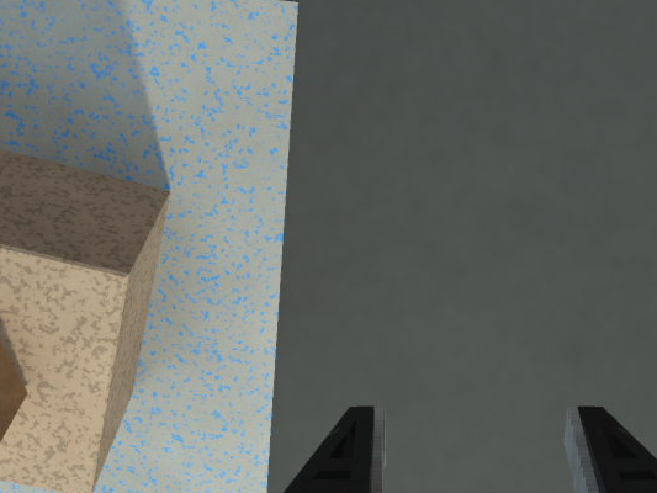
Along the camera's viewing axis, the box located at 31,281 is 0.258 meters out.
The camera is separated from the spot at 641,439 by 0.342 meters.
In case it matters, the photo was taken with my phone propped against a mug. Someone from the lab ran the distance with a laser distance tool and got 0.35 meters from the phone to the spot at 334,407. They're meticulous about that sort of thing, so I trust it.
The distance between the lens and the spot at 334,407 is 0.35 meters.
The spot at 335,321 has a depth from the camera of 0.332 meters.
